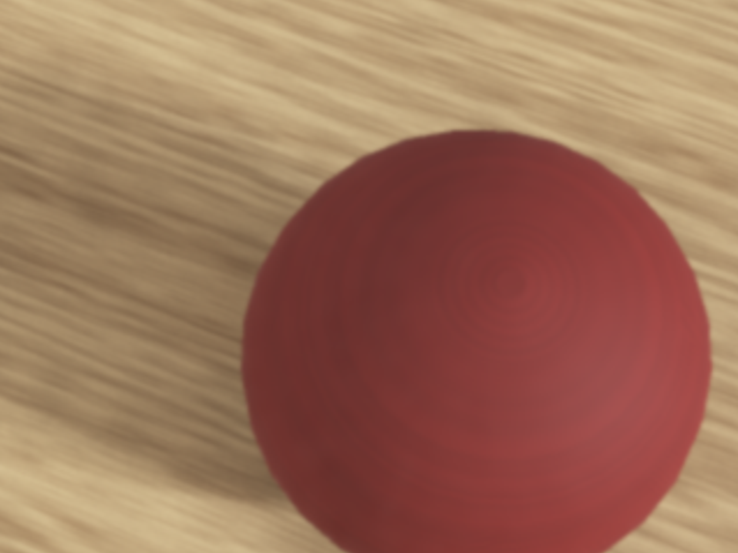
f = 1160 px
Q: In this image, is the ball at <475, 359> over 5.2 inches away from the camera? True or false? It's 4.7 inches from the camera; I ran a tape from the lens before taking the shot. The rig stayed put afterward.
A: false
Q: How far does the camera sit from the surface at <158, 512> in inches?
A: 6.5 inches
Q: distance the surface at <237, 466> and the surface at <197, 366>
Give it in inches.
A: 0.7 inches
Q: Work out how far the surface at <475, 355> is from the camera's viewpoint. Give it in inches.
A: 4.7 inches
